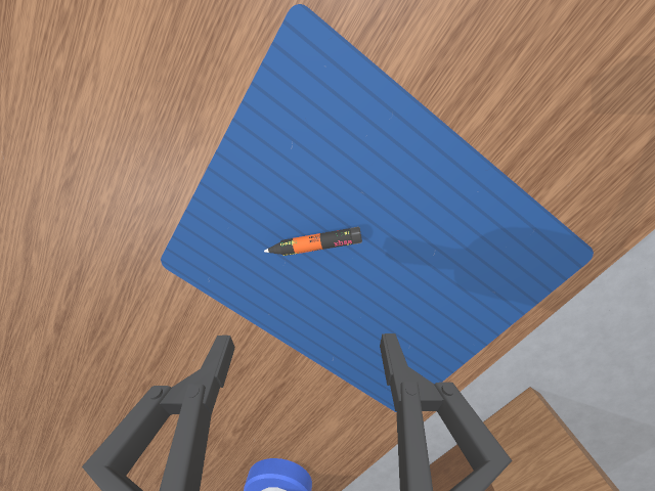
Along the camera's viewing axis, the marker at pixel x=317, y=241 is 221 mm out.
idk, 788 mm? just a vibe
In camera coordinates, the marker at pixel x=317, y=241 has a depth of 221 mm.
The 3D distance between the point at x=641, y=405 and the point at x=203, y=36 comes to 2159 mm.
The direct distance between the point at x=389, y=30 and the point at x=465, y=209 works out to 146 mm.
